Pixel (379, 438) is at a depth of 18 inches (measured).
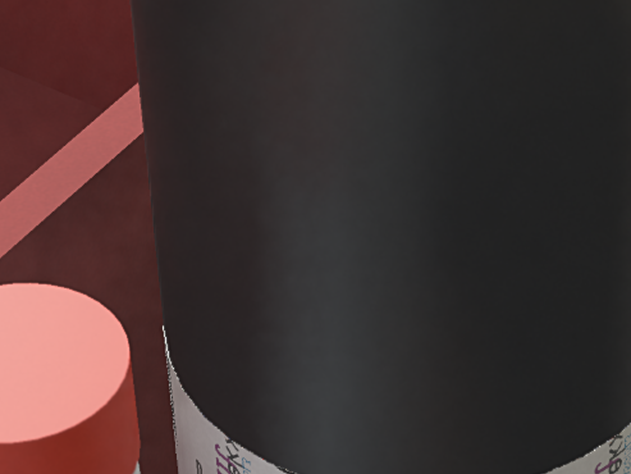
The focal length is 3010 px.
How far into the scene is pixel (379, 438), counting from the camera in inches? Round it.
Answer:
18
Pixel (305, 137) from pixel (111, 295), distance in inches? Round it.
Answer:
4
